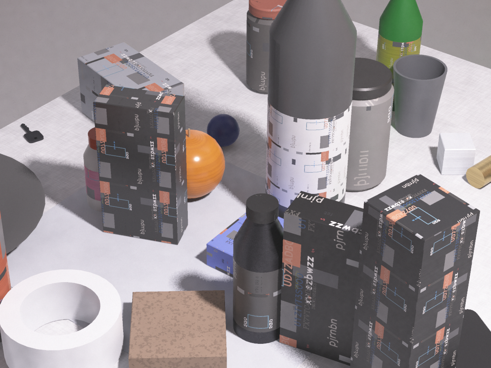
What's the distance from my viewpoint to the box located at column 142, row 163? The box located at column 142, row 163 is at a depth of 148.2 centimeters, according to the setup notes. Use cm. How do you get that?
Distance from the camera ≈ 148.2 cm (as stated)
So the depth is 148.2 cm.
